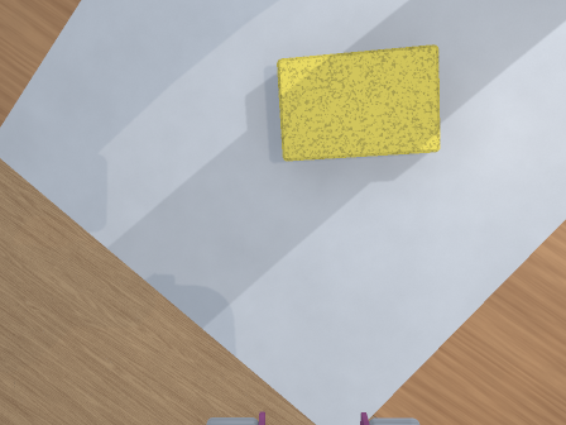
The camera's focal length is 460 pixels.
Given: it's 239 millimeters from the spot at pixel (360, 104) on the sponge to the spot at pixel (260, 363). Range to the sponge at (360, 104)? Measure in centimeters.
34.1 centimetres
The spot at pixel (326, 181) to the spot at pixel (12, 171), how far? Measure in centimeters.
127 centimetres
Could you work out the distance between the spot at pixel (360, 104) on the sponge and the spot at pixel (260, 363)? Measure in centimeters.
23.9 centimetres
